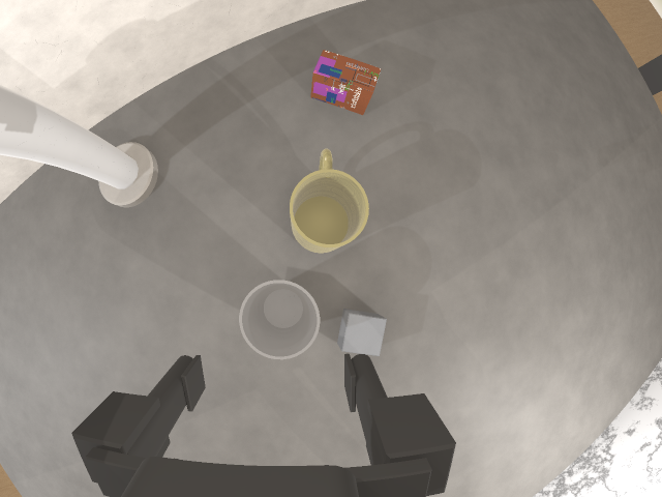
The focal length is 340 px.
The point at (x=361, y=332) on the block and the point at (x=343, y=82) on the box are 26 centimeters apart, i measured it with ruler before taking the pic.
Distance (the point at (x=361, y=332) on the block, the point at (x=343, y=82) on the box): 26 centimeters
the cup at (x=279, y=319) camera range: 35.8 centimeters
